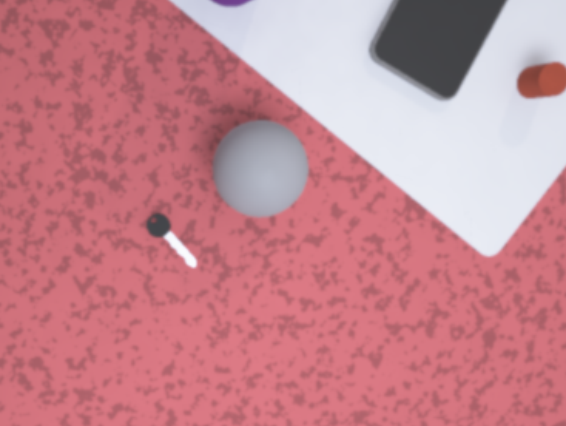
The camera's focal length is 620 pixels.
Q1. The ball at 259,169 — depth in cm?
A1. 40.1 cm.

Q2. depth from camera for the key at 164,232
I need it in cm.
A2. 45.4 cm.

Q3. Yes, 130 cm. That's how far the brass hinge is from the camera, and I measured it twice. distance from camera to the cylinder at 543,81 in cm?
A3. 48.2 cm.

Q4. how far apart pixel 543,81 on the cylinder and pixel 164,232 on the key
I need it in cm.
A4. 30 cm.

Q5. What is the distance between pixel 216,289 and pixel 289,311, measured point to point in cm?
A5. 6.1 cm.

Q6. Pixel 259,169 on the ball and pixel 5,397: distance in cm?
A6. 26.1 cm.

